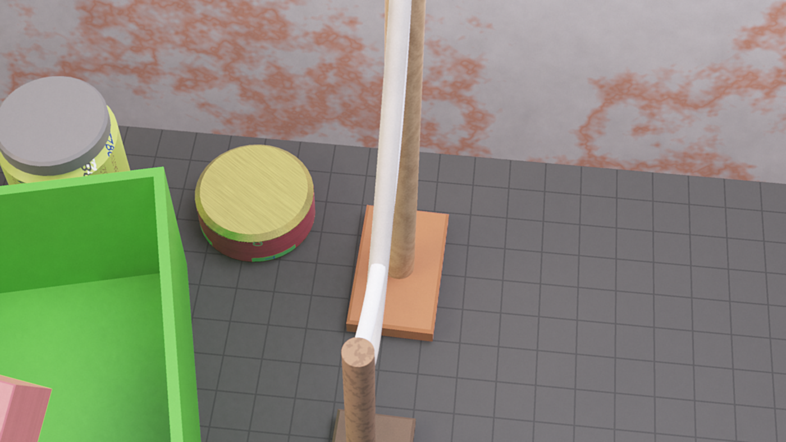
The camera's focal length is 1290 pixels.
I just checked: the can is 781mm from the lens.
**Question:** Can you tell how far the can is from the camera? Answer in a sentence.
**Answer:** Relative to the camera, the can sits at a depth of 781mm.

